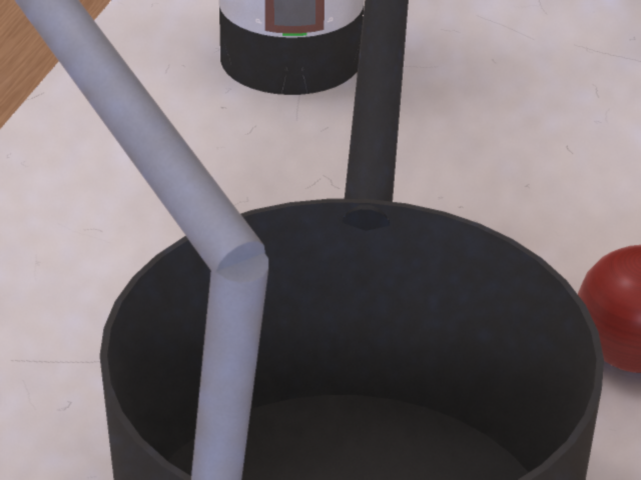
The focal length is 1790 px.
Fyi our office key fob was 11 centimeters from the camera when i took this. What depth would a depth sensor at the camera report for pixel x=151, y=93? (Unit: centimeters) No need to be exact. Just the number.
108
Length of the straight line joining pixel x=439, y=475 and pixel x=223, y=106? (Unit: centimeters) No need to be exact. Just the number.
33
